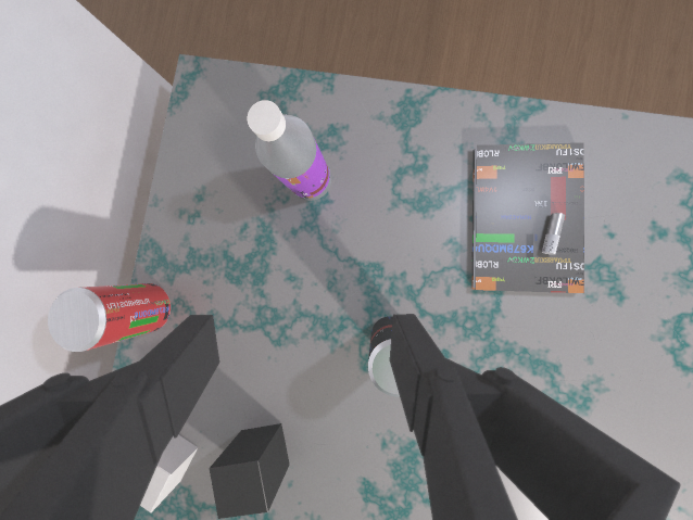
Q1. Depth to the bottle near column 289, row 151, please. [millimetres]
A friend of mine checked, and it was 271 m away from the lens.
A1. I think there's been a mix-up: it looks like 271 mm, not 271 m.

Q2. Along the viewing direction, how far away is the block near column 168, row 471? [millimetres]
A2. Maybe 362 mm.

